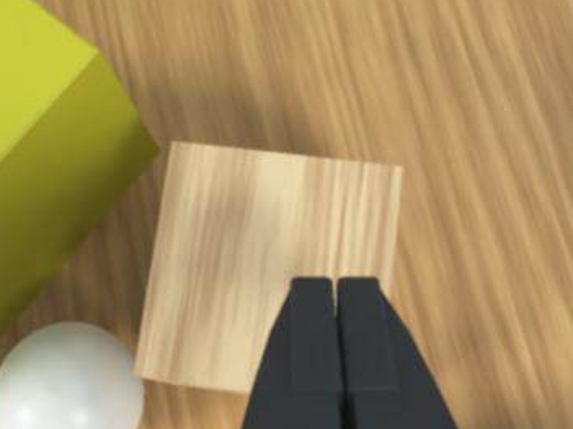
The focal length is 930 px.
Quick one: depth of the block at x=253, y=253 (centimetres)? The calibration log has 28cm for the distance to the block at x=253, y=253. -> 28cm.
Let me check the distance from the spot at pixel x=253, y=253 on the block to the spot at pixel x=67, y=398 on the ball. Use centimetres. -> Approx. 7.7cm.
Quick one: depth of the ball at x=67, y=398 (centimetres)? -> Approx. 29.5cm.
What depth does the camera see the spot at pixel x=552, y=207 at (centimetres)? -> Approx. 35.3cm.
